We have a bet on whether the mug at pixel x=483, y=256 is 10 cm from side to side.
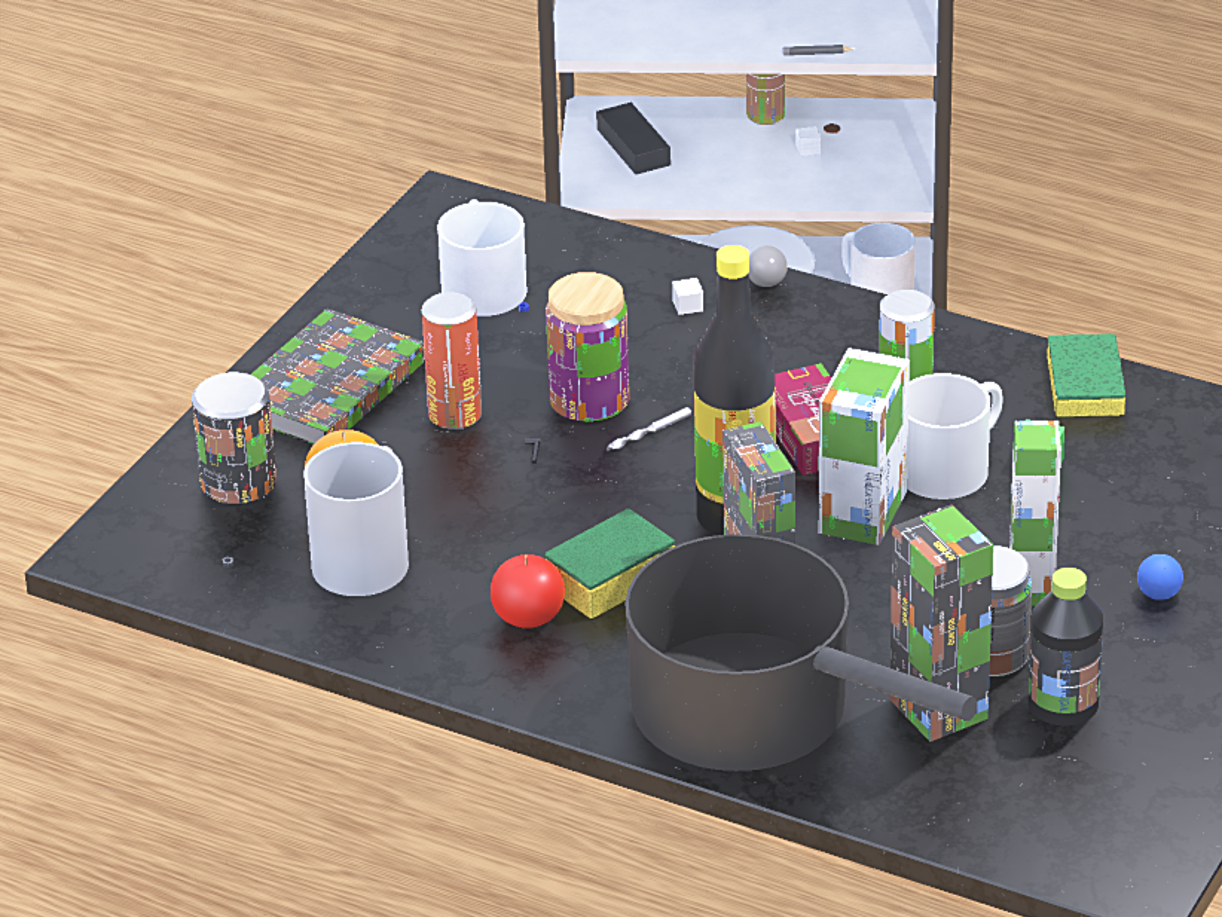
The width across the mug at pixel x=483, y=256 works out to 8 cm.
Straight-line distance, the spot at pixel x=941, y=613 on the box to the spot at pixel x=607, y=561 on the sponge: 38 cm.
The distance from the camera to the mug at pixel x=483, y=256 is 447 cm.
